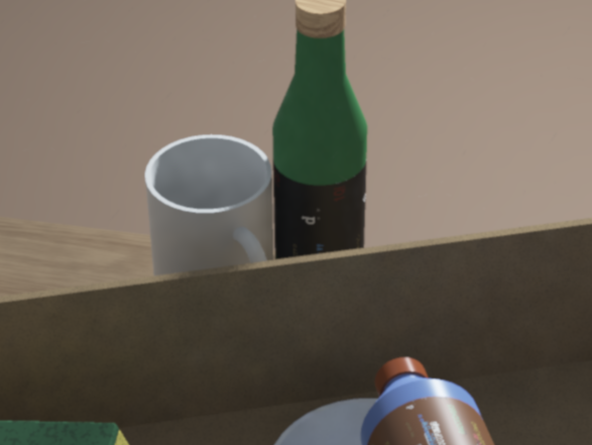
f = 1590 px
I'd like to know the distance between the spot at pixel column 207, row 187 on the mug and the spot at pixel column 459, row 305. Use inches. 7.7 inches
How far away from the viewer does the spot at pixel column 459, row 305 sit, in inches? 38.7 inches
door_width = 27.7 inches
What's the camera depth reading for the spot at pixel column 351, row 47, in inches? 111.3 inches
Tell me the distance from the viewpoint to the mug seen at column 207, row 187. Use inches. 42.1 inches
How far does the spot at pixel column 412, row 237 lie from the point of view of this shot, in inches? 95.4 inches
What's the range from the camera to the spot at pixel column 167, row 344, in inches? 37.6 inches
